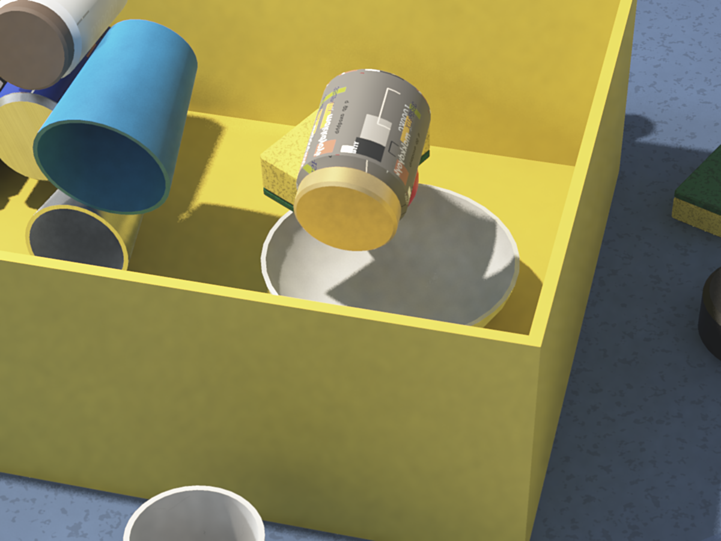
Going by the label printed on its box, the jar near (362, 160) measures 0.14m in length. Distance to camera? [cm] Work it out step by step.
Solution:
Physical span = 14.0 cm (your figure)
Endpoints: (337, 247), (384, 71)
Span in the image = sqrt((384 - 337)**2 + (247 - 71)**2) = 182 px
Focal length ~ 1930 px
Distance from the camera = focal length * physical span / span in the image = 1930 * 14.0 / 182 = 148.5 cm
